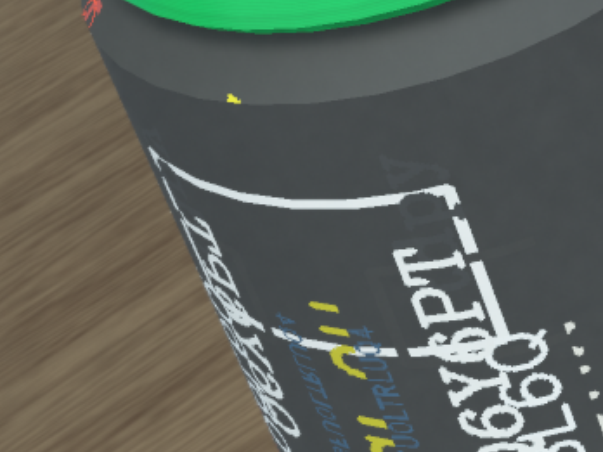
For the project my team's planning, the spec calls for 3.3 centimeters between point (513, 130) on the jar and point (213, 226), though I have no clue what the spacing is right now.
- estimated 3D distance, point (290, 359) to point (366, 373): 1.1 centimeters
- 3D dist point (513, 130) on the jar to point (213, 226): 3.9 centimeters
